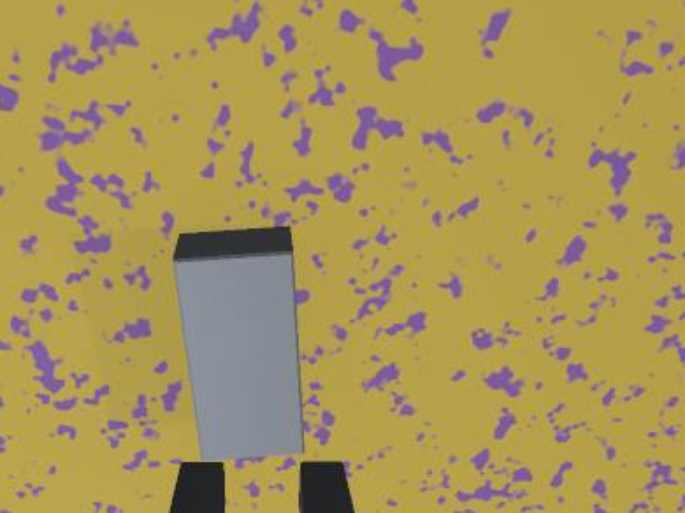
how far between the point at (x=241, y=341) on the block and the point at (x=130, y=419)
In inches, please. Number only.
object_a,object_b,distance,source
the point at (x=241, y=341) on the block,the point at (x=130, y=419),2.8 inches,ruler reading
2.8
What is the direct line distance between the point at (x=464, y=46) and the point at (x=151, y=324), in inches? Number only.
5.6
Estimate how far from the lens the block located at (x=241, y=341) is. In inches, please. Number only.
8.5
